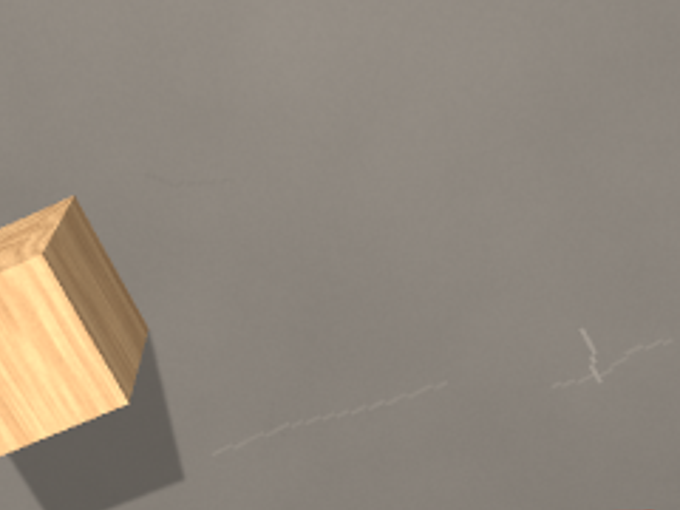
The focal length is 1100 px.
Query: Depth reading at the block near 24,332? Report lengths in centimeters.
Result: Looks like 14.8 cm.
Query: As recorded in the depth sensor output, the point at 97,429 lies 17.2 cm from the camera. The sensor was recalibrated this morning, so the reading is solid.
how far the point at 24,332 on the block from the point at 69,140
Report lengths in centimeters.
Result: Straight line: 3 cm.
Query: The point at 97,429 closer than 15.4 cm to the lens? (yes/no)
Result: no
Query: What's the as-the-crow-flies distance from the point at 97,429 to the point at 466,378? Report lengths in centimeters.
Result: I get 5.9 cm.
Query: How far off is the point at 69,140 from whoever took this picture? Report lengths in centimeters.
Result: That's 15.5 cm.
